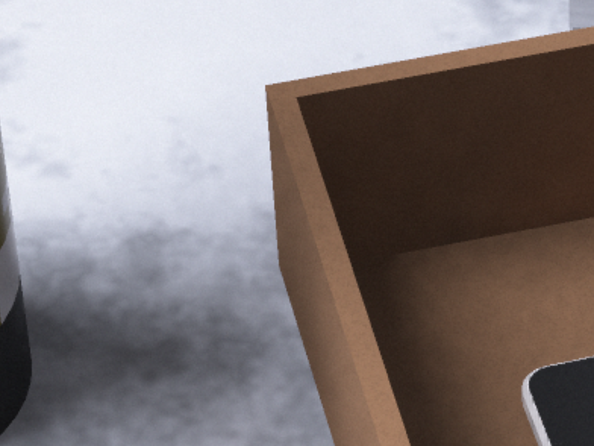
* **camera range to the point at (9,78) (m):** 1.39
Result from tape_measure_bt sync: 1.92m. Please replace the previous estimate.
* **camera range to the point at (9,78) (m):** 1.92
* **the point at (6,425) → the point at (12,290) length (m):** 0.06
